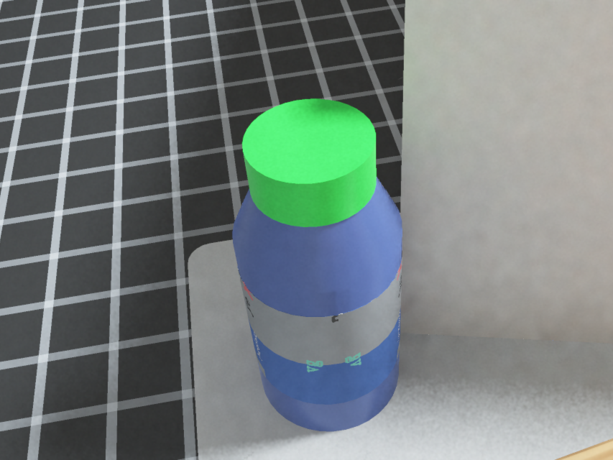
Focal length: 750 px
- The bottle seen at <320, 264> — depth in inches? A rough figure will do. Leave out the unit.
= 7
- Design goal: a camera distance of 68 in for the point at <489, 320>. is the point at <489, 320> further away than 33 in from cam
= No.
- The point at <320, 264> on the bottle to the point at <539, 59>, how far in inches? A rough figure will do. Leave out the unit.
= 3
